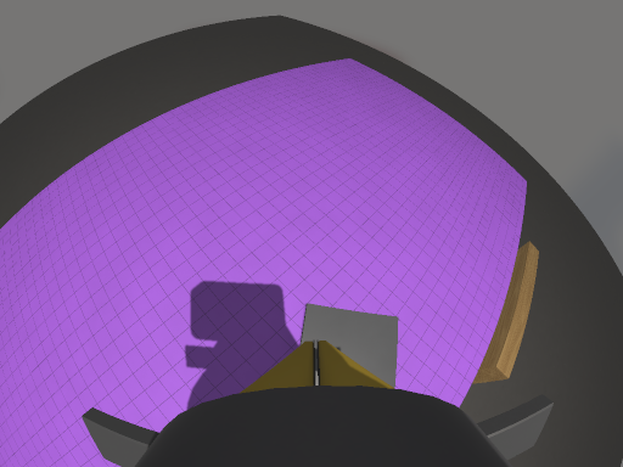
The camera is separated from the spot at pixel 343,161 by 36.2 cm.
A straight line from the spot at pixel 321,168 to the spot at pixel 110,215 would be 29 cm long.
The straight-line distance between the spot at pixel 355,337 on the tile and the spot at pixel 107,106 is 269.3 cm.
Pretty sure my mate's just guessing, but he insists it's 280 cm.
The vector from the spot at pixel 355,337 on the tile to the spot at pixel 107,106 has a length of 269.3 cm.
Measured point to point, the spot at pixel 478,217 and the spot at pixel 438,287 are 17.5 cm apart.
